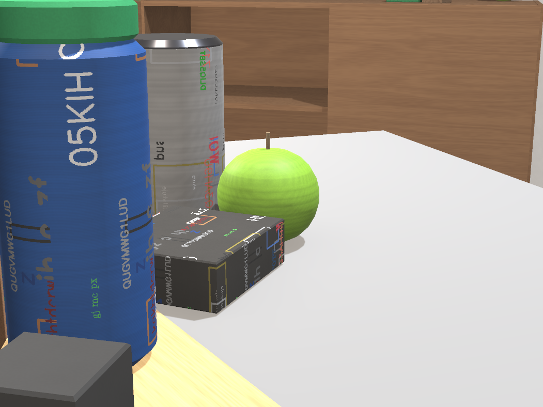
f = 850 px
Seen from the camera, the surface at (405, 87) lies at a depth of 158.6 cm.
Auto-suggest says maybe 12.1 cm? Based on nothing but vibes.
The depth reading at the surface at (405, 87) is 158.6 cm.
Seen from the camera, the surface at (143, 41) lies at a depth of 49.7 cm.
